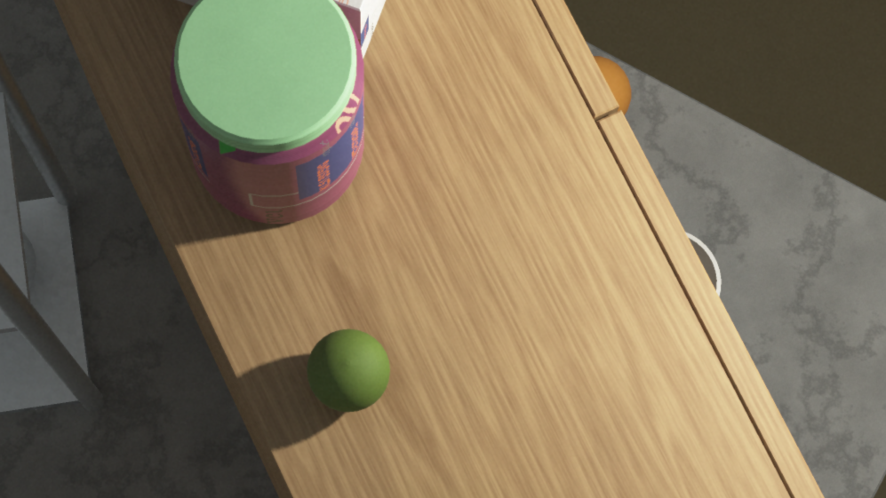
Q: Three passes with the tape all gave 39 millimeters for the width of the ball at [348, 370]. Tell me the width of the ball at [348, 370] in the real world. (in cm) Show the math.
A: Actual span ≈ 3.9 cm (from the question)
So the width is 3.9 cm.
